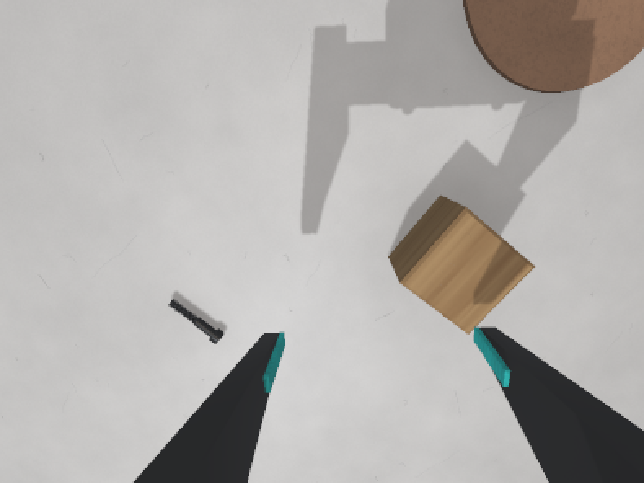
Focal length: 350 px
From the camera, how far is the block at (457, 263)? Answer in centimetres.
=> 13.9 cm.
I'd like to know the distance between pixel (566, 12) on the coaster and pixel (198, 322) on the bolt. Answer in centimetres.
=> 22.2 cm.
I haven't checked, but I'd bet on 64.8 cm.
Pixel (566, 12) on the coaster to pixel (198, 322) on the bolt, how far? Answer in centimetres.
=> 22.2 cm.
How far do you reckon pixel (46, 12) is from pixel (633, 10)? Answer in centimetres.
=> 24.5 cm.
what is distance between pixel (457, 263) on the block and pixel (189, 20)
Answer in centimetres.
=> 15.1 cm.
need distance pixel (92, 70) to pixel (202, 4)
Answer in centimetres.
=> 5.7 cm.
